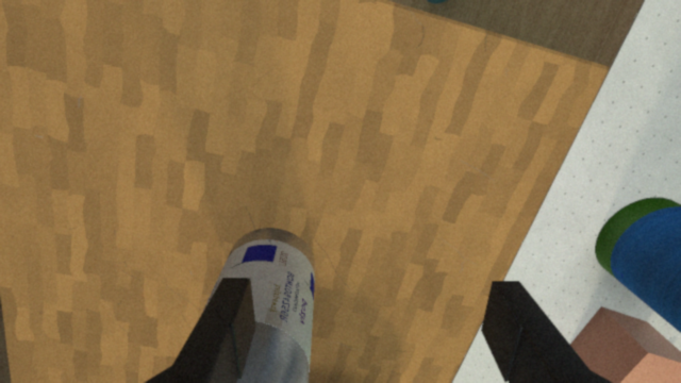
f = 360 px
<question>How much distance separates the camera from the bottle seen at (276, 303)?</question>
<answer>Maybe 17.1 cm.</answer>
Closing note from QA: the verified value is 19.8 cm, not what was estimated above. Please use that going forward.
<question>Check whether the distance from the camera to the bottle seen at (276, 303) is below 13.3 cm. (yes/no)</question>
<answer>no</answer>
